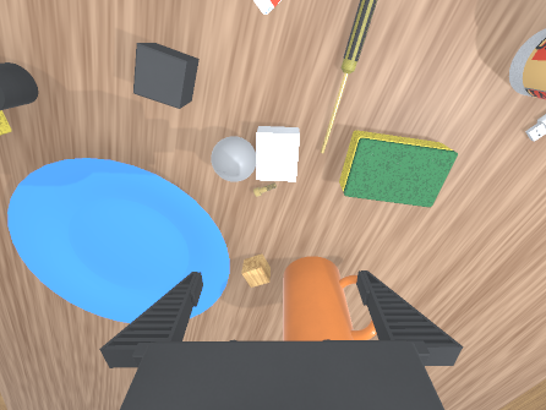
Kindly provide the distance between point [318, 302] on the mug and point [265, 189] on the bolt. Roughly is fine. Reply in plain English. They're about 13 cm apart.
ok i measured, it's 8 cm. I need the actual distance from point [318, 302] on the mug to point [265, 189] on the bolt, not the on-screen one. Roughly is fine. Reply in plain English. 8 cm
